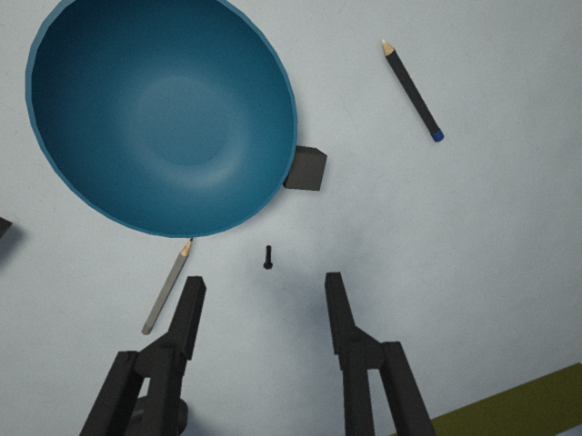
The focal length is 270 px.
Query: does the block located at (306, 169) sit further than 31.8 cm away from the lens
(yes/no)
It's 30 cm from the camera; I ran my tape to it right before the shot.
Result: no
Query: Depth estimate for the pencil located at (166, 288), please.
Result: Depth: 35.8 cm.
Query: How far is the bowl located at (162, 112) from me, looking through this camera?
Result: 27.4 cm.
